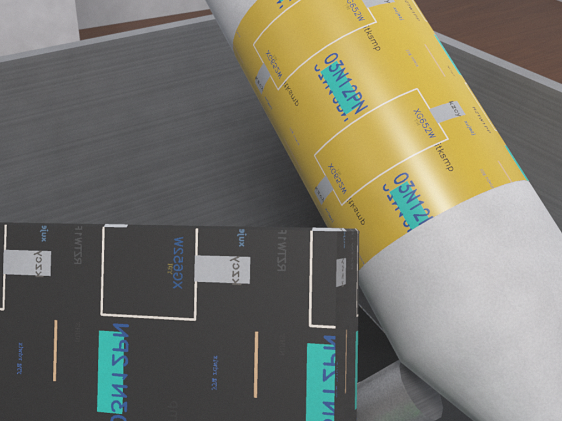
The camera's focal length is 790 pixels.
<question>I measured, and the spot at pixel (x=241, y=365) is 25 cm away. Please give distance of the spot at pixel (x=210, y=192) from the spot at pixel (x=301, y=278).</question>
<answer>around 31.8 cm</answer>
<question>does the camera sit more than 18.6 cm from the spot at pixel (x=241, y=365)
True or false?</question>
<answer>true</answer>
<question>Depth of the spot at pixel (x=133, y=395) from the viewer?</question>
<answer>around 26 cm</answer>
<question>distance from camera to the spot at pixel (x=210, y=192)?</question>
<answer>around 55.6 cm</answer>
